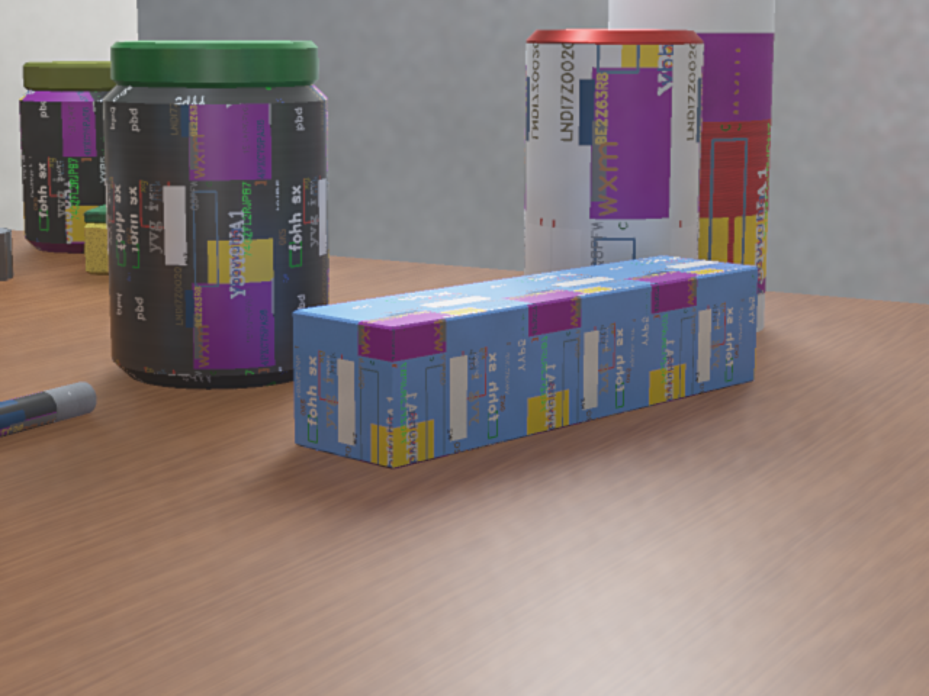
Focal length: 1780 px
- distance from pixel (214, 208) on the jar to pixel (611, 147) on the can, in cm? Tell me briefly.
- Going straight from pixel (214, 208) on the jar to pixel (611, 147) on the can covers 14.6 cm.
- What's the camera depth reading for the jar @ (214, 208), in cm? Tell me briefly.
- The jar @ (214, 208) is at a depth of 59.6 cm.
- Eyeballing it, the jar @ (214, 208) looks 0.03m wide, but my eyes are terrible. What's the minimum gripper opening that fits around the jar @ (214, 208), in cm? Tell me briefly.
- Edge to edge, the jar @ (214, 208) spans 7.6 cm.
